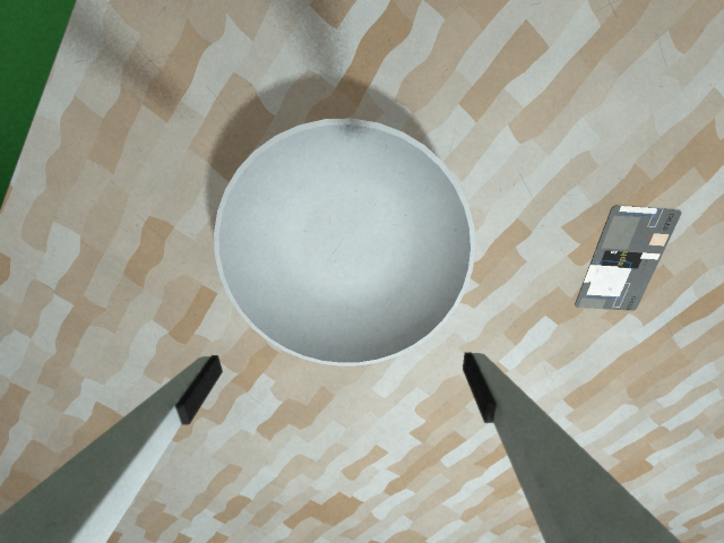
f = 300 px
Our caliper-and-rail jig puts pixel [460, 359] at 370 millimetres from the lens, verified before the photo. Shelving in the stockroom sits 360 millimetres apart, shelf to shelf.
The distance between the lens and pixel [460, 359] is 370 millimetres.
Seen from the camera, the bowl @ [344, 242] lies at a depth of 307 millimetres.
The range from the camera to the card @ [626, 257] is 320 millimetres.
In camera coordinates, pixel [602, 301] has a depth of 340 millimetres.
